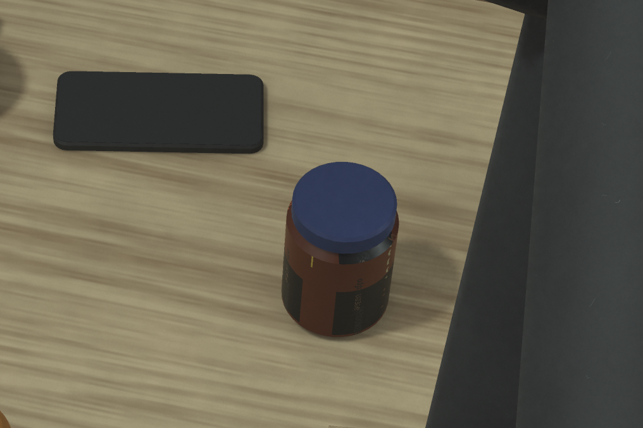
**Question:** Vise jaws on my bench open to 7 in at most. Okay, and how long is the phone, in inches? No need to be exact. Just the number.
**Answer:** 6

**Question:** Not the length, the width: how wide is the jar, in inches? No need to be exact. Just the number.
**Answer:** 3

